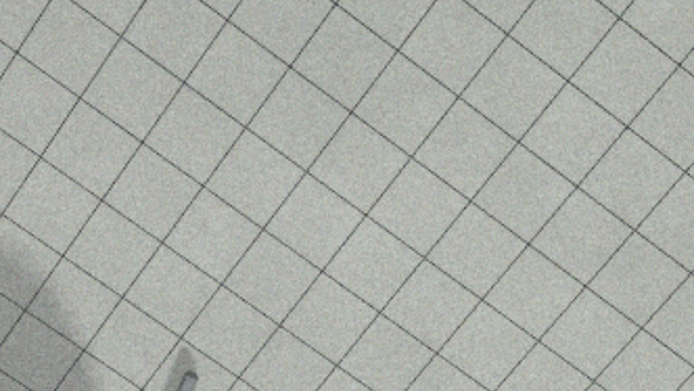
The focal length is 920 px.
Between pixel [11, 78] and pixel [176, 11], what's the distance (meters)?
0.04 metres.
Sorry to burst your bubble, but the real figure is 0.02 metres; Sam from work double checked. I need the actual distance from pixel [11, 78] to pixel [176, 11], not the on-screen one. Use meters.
0.02 metres.
